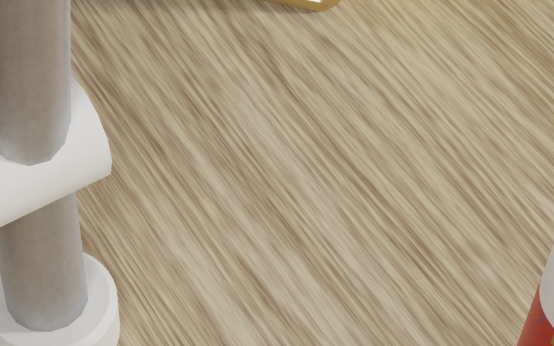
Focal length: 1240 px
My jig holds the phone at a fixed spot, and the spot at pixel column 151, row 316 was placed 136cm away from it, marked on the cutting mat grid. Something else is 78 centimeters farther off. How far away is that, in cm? 214 centimeters
